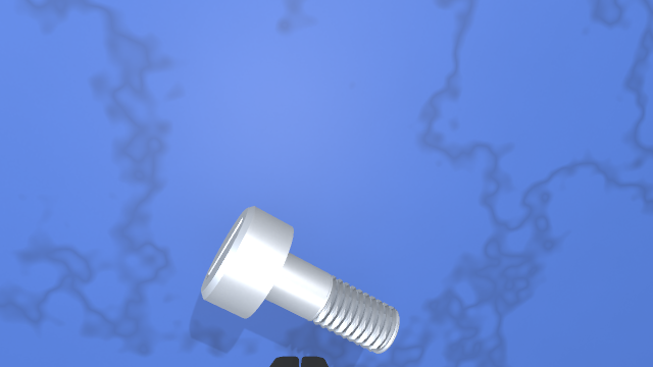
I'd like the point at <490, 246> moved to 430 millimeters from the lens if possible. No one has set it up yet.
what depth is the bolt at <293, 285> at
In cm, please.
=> Around 12.3 cm.
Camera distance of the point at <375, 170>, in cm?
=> Around 14.2 cm.
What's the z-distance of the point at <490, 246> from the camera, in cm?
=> Around 15.5 cm.
